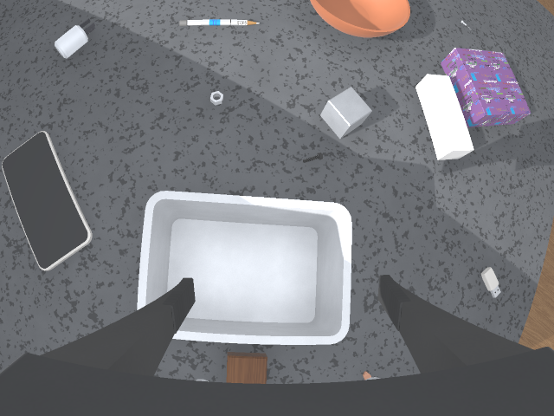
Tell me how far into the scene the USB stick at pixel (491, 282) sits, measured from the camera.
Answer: About 0.339 meters
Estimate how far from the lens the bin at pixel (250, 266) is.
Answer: About 0.315 meters
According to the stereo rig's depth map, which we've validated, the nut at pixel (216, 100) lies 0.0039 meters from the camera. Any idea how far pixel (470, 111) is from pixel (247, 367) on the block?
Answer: About 0.397 meters
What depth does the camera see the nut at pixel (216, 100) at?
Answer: Roughly 0.342 meters. The 0.0039 meters figure must have the wrong number or unit.
